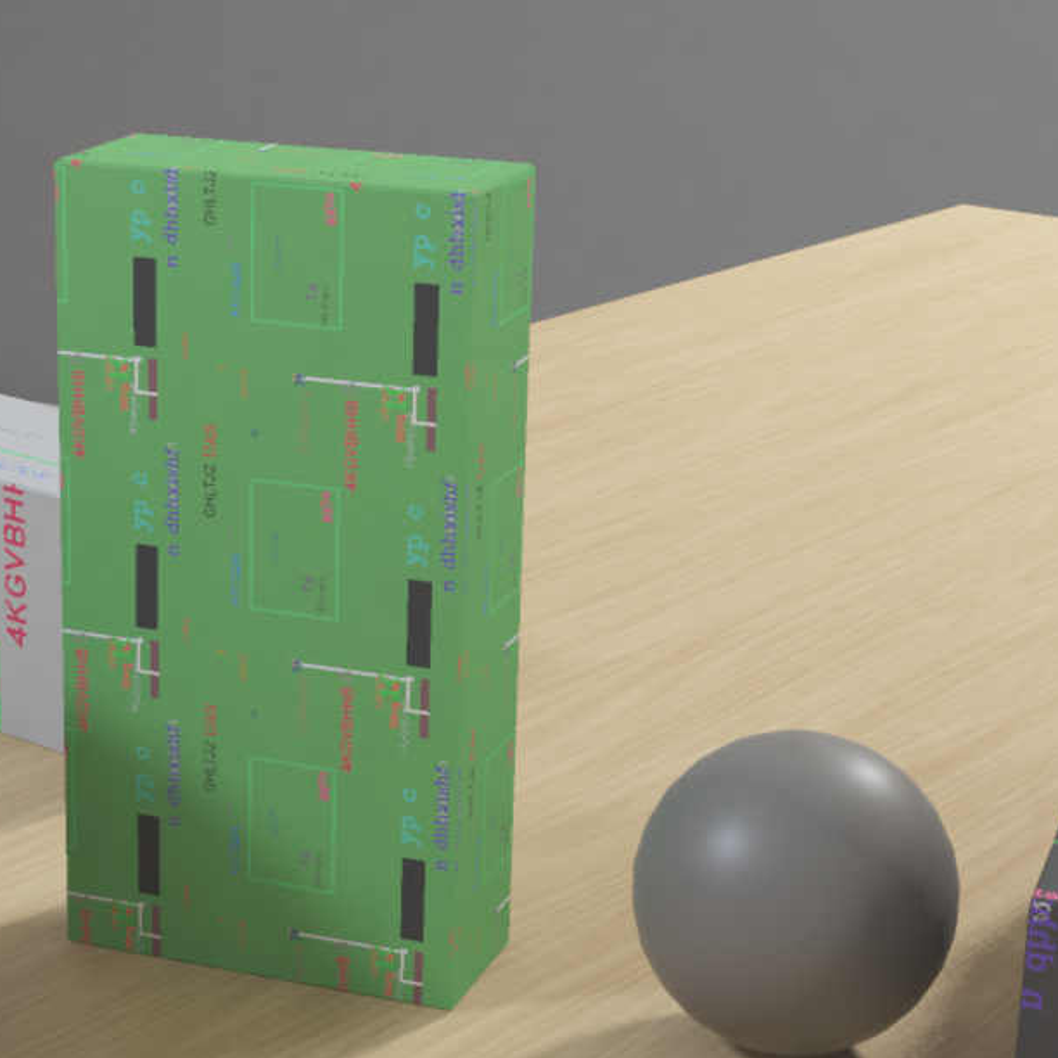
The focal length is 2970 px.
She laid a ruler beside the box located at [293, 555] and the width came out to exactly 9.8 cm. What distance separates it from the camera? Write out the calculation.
Physical size = 9.8 cm, as given
Opposite edges: (61, 564), (521, 580)
Size in the image = √((521 - 61)² + (580 - 564)²) = 460 px
Distance from the camera = focal length · physical size / size in the image = 2970 · 9.8 / 460 = 63.3 cm
